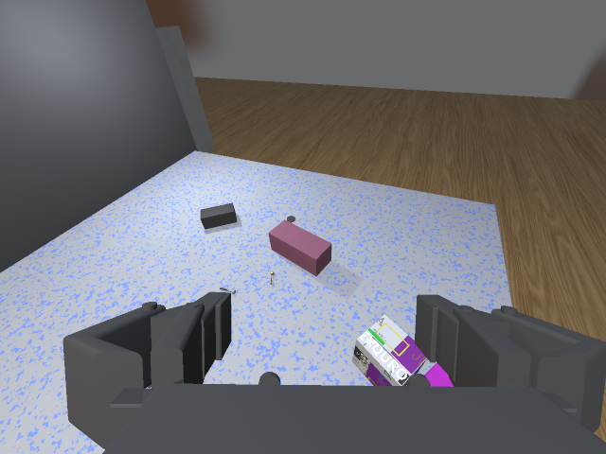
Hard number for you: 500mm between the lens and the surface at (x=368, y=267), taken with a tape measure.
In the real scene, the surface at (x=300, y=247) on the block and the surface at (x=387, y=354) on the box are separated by 233mm, point to point.
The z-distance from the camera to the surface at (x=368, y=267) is 500mm.
